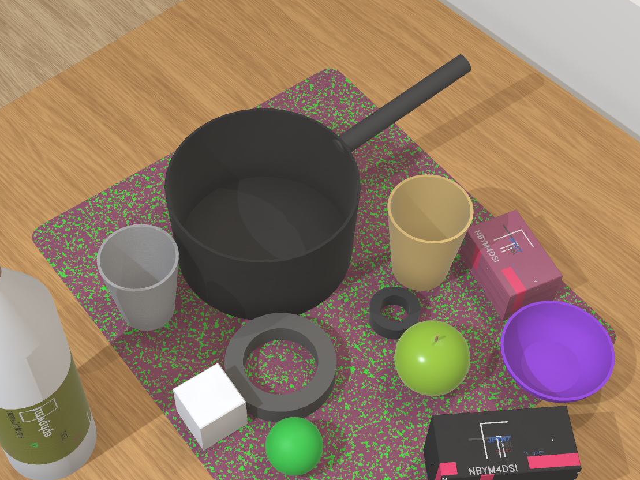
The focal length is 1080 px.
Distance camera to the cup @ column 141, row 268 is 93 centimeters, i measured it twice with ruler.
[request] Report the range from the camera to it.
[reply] 93 centimeters
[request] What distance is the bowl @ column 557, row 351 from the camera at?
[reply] 92 centimeters
